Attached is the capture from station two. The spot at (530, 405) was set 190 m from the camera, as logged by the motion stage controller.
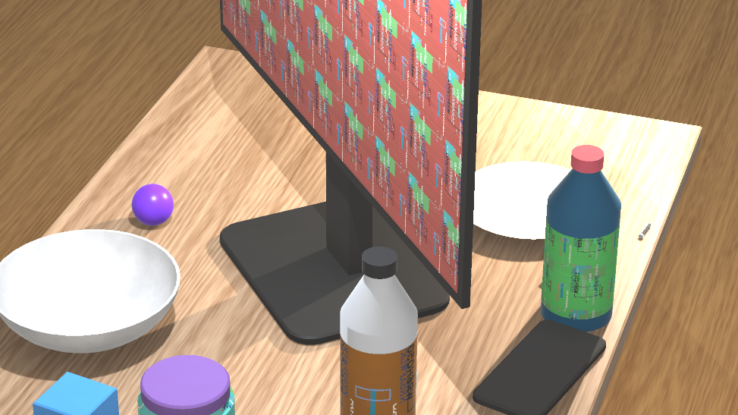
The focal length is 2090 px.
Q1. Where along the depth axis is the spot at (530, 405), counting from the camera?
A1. Roughly 188 cm. The 190 m figure must have the wrong number or unit.

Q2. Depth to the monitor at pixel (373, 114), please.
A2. ~187 cm

